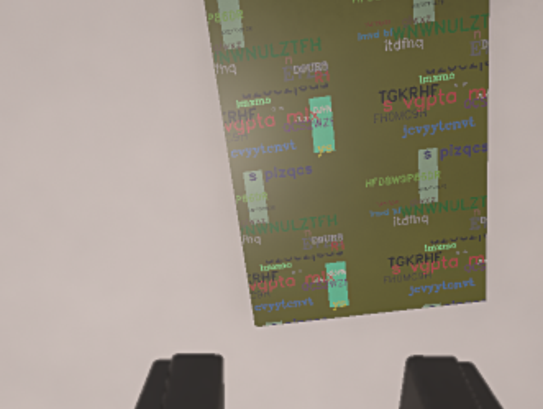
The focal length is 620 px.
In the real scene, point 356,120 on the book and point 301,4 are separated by 6.1 cm, point to point.
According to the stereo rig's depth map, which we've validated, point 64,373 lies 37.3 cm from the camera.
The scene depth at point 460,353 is 37.1 cm.
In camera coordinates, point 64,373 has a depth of 37.3 cm.
